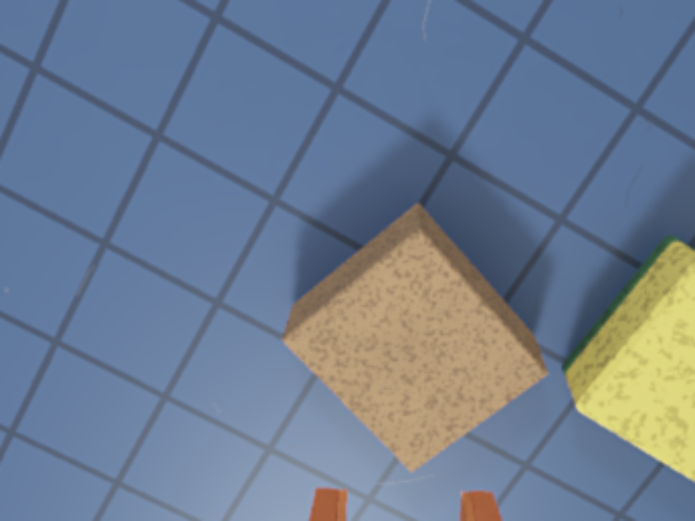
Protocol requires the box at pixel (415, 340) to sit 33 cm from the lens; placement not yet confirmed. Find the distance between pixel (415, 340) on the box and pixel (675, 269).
approx. 8.6 cm
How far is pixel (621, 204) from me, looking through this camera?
approx. 28.3 cm
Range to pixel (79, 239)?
approx. 29.9 cm
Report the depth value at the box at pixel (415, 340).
approx. 27.1 cm
